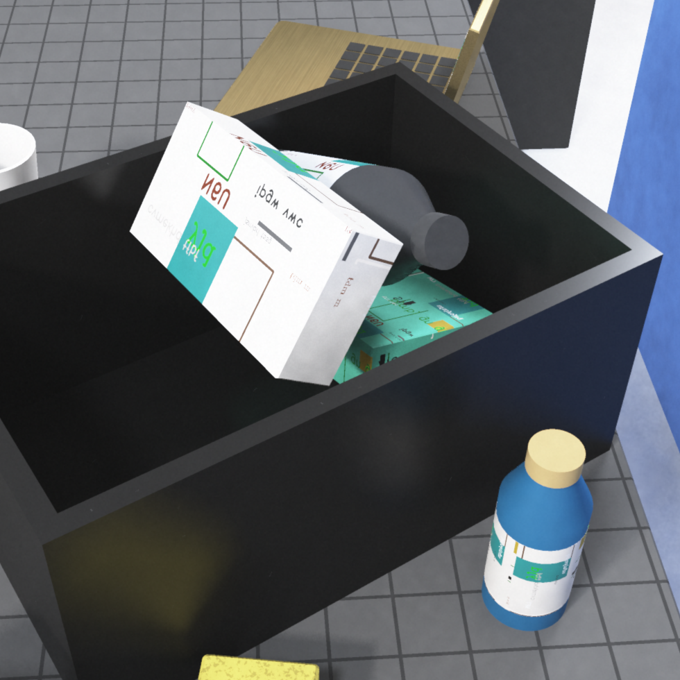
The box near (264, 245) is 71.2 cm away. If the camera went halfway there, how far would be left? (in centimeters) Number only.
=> 35.6
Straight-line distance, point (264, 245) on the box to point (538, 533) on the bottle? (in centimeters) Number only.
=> 24.7
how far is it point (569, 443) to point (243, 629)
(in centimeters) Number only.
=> 24
